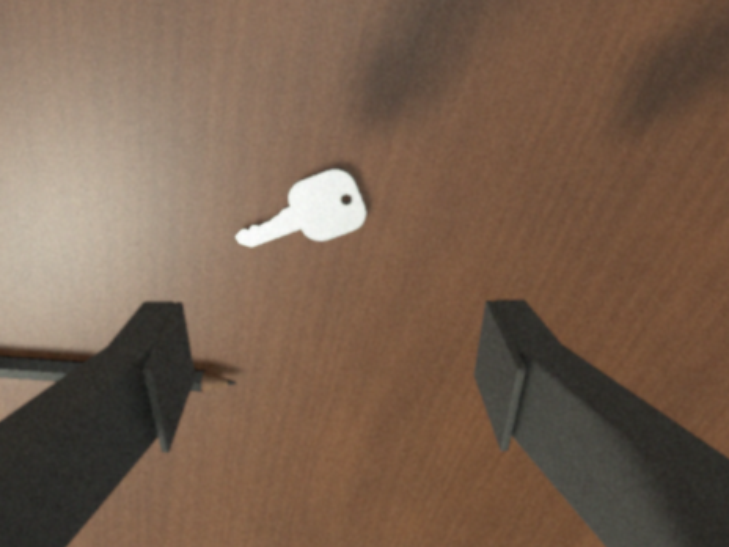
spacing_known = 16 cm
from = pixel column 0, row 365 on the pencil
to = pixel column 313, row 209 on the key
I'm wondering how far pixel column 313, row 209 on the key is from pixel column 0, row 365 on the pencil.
No need to estimate: it's 16 cm.
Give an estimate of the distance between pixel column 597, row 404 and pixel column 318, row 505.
I get 23.8 cm.
